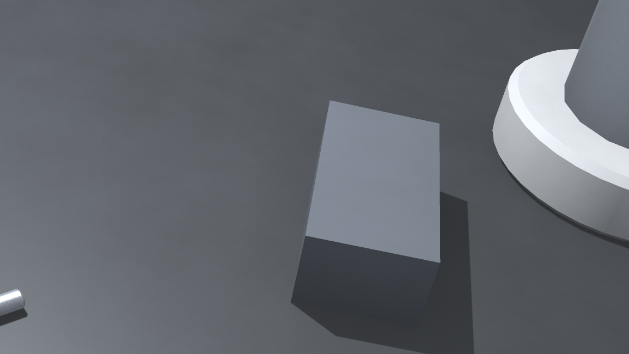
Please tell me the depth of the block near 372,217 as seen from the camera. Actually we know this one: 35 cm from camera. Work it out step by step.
Distance from the camera ≈ 35.0 cm (from the question)
Answer: 35.0 cm
